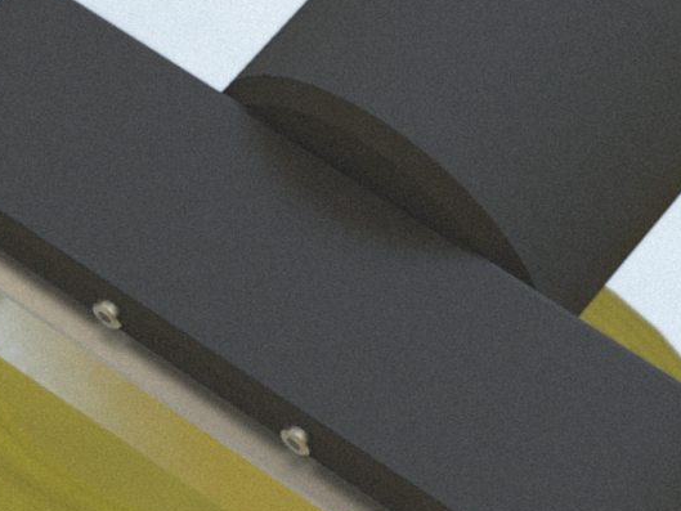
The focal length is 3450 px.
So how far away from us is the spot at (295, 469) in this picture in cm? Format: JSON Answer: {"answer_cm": 48.2}
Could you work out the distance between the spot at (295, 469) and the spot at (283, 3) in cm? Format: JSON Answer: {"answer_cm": 59.6}
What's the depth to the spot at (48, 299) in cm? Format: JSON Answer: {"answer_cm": 49.7}
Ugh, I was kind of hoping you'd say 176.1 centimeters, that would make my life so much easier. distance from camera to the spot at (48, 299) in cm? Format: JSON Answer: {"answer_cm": 49.7}
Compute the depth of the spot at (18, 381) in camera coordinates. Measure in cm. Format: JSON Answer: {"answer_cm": 82.8}
